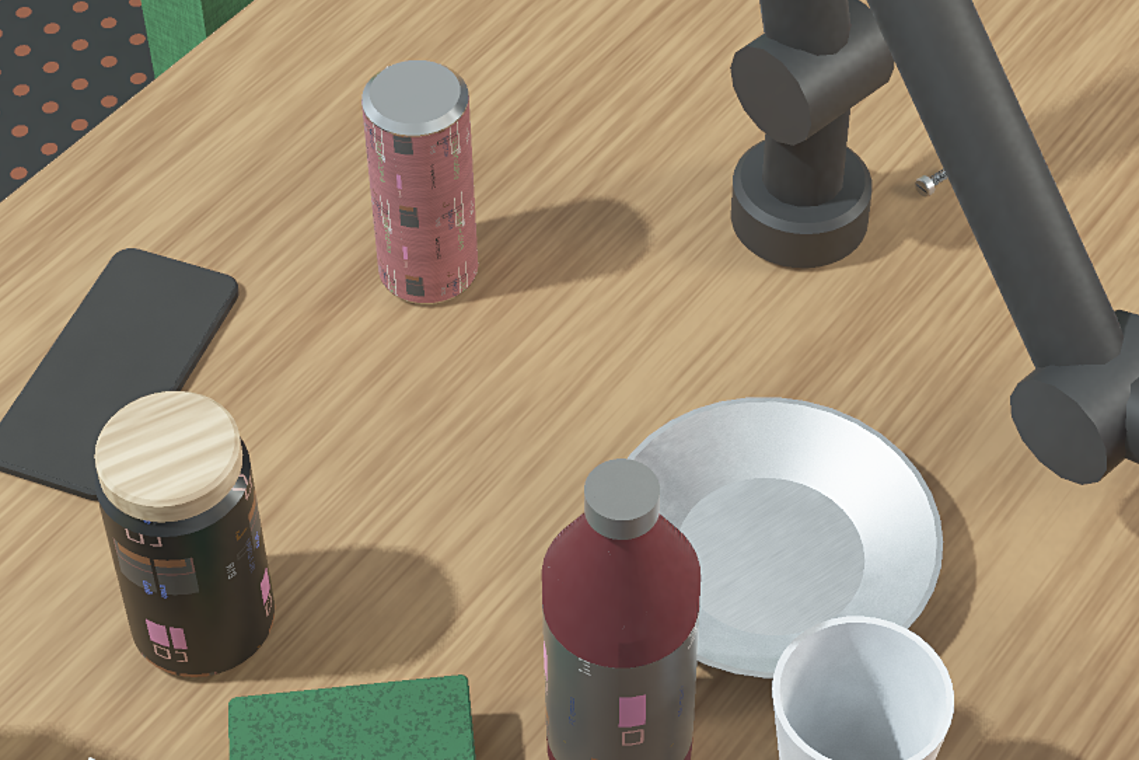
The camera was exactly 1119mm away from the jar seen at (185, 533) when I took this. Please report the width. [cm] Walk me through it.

Depth: about 111.9 cm (as stated)
Opposite edges: (109, 547), (260, 520)
Size in pixels = sqrt((260 - 109)^2 + (547 - 520)^2) = 153 px
Focal length: about 2420 px
Actual size = depth * size in pixels / focal length = 111.9 * 153 / 2420 = 7.1 cm
